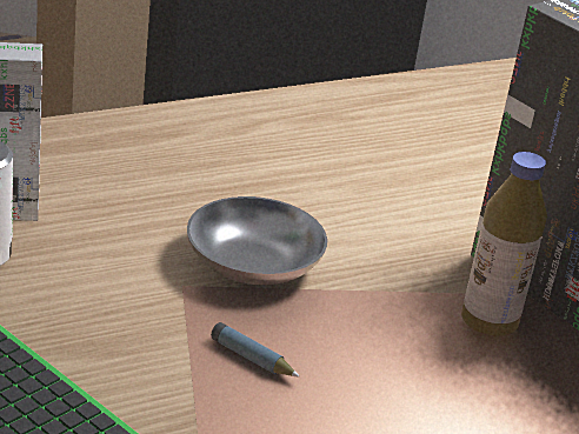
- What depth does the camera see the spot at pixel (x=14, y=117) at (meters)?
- 1.4 meters
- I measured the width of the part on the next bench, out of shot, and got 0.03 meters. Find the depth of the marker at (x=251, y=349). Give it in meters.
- 1.3 meters
